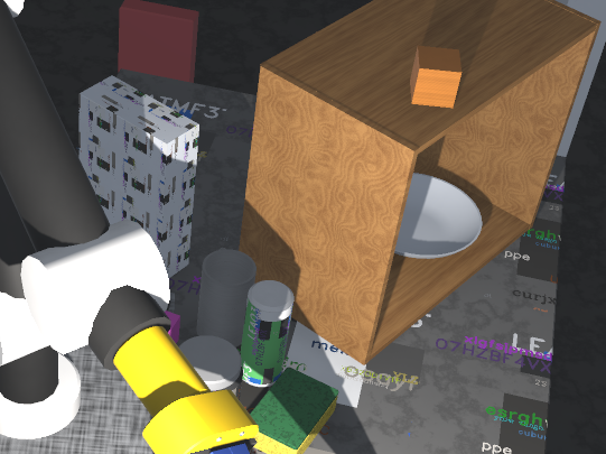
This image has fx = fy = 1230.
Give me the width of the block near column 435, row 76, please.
0.05 m
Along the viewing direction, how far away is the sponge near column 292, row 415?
1.41 m
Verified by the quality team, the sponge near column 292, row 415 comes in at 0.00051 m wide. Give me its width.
0.00051 m can't be right. It looks like about 0.07 m.
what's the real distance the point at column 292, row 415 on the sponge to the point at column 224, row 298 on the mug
0.17 m
